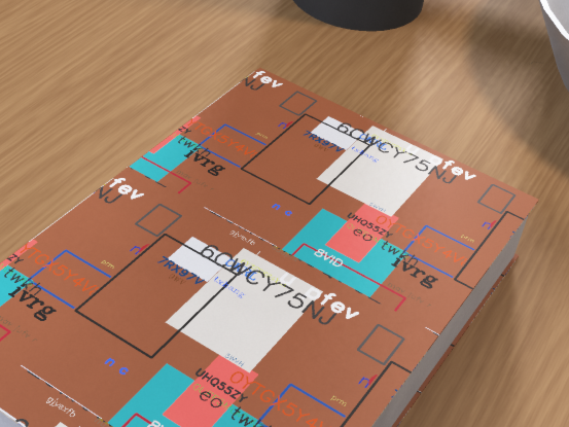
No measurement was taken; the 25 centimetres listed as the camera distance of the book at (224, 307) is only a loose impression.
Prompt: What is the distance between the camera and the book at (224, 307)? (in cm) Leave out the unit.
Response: 34

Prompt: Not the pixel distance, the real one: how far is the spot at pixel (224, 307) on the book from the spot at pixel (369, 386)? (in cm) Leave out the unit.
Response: 6

